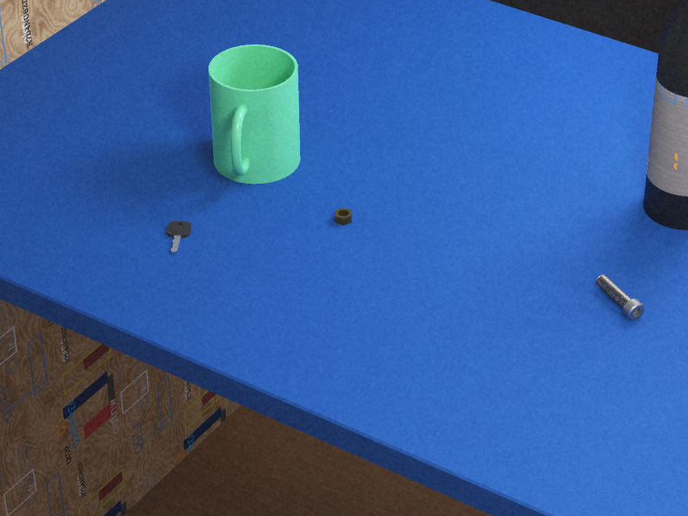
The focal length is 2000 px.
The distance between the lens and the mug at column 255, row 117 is 195 centimeters.
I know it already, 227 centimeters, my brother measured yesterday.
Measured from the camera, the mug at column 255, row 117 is 227 centimeters away.
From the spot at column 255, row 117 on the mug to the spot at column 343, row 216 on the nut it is 15 centimeters.
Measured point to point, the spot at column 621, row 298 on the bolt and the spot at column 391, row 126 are 43 centimeters apart.
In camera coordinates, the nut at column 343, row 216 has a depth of 225 centimeters.
